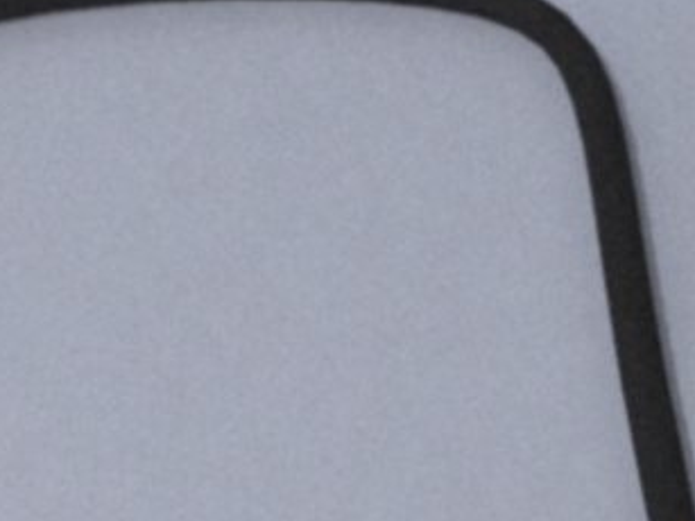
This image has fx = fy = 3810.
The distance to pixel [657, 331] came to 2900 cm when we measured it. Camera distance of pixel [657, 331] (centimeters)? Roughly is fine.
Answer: 2900 cm can't be right. It looks like about 52 cm.
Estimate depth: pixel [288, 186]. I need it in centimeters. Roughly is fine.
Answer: 54 cm
